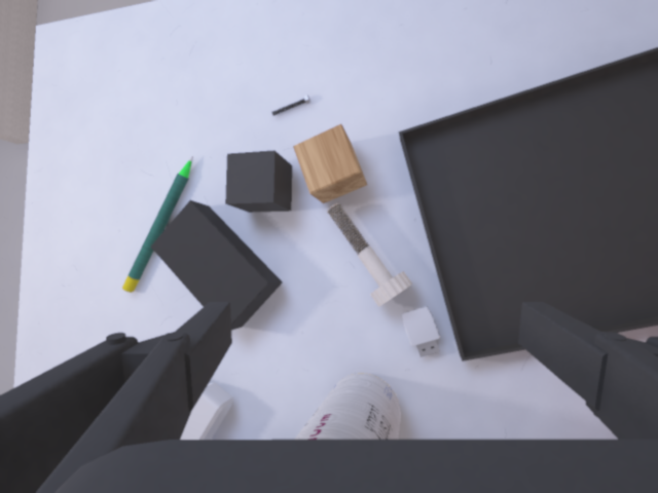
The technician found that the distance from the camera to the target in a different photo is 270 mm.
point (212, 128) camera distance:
318 mm
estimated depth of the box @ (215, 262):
276 mm
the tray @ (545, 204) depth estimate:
248 mm
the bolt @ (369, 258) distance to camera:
257 mm
